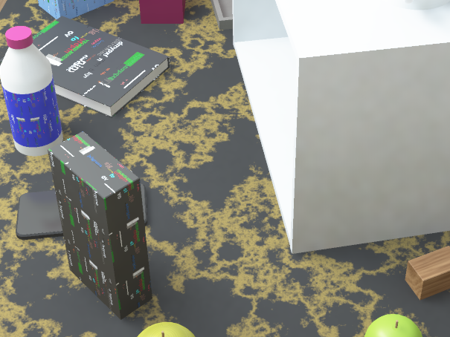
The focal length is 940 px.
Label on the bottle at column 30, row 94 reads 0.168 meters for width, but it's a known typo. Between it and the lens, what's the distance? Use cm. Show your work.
Real size: about 5.8 cm
Endpoints: (4, 95), (53, 86)
Size in pixels = sqrt((53 - 4)^2 + (95 - 86)^2) = 50 px
Depth = focal length * real size / size in pixels = 940 * 5.8 / 50 = 109.0 cm
